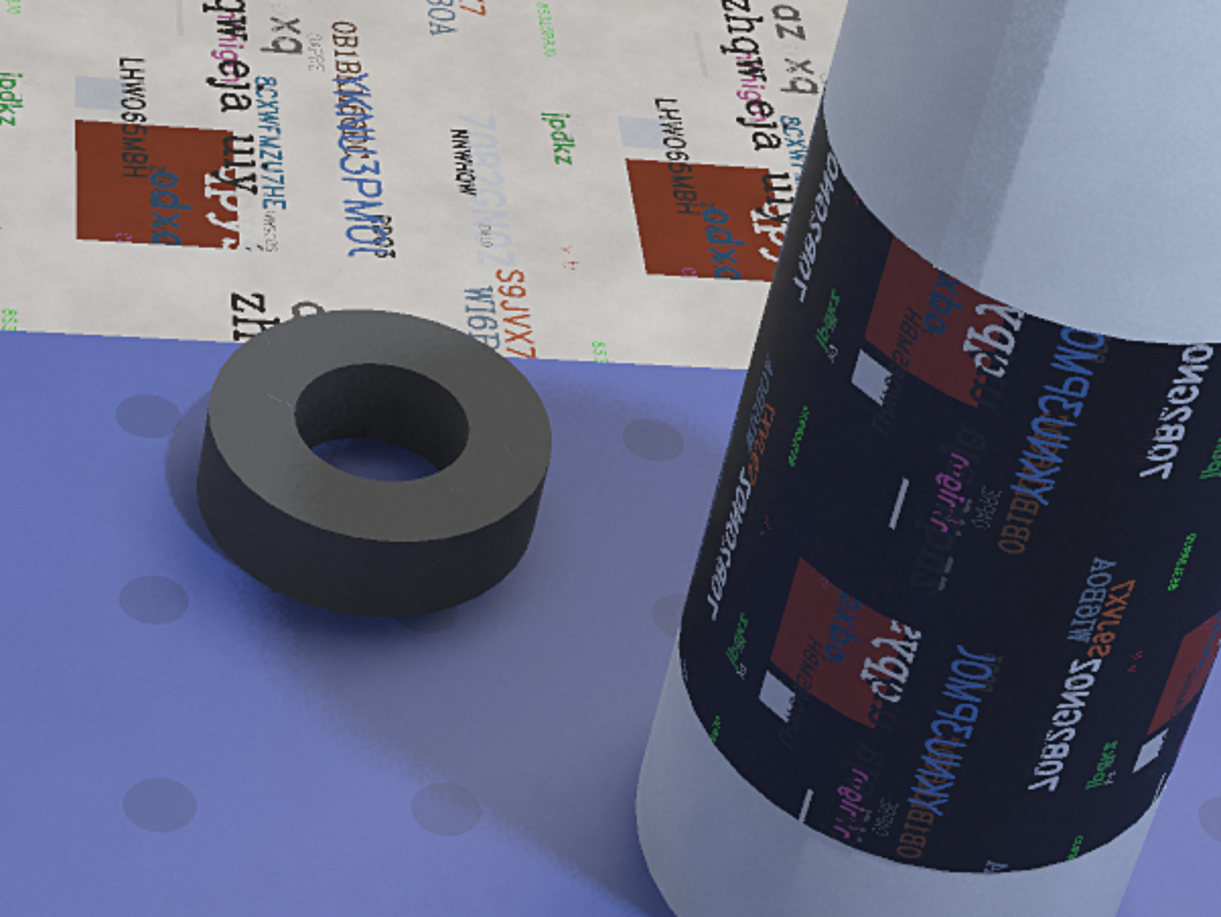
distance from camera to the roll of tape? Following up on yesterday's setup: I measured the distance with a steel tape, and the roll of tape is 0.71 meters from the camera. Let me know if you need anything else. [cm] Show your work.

Distance = 71.0 cm (as stated)
There's nothing to calculate: the depth is 71.0 cm.
